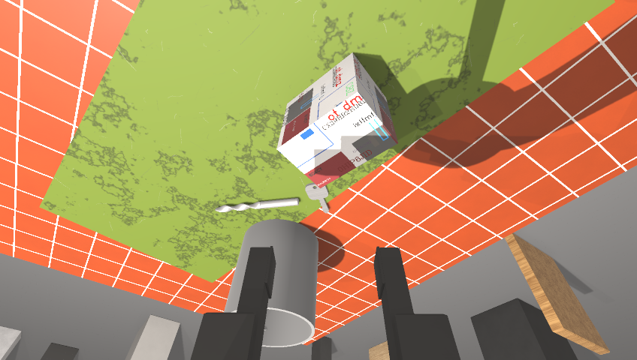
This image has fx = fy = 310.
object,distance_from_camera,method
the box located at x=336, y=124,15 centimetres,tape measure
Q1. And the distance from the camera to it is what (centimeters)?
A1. Depth: 15 centimetres.

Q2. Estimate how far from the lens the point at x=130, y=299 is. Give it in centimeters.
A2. 162.2 centimetres.

